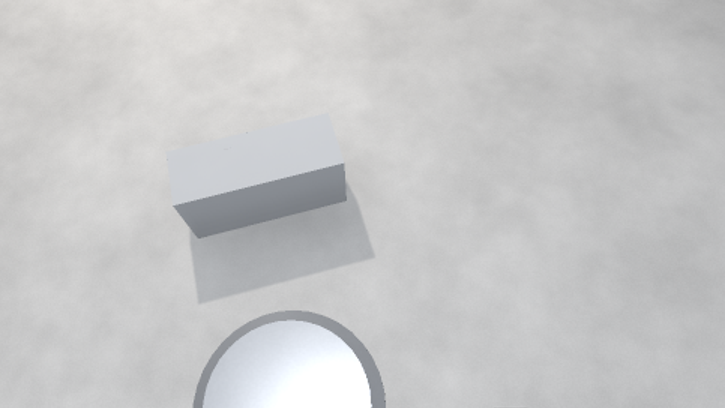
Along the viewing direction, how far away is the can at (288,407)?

124mm.

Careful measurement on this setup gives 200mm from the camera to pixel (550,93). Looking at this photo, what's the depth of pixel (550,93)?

200mm.

